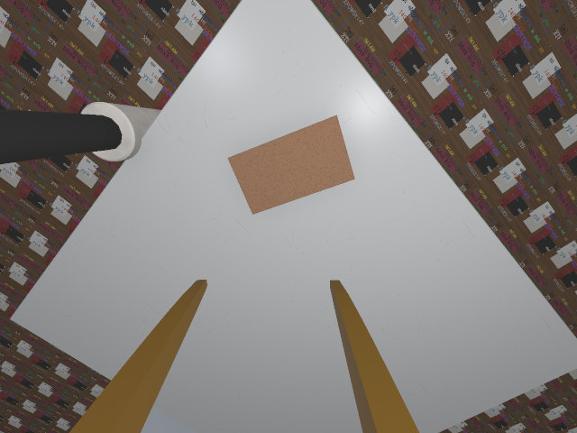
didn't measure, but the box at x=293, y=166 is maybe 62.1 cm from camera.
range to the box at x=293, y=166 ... 37.4 cm
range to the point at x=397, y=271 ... 46.3 cm
